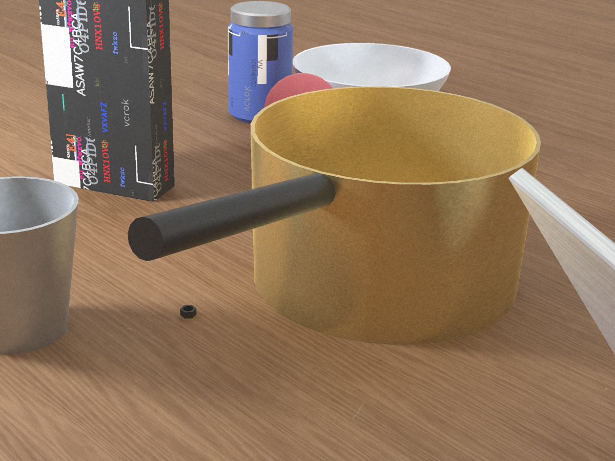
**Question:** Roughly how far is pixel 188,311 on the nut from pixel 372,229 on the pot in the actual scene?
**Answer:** 14.5 centimetres.

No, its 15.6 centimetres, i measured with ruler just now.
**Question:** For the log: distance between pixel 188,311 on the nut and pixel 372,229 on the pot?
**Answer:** 15.6 centimetres.

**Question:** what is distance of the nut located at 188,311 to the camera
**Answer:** 73.9 centimetres.

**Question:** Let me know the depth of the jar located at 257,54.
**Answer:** 109 centimetres.

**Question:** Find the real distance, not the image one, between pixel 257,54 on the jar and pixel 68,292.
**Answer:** 46.4 centimetres.

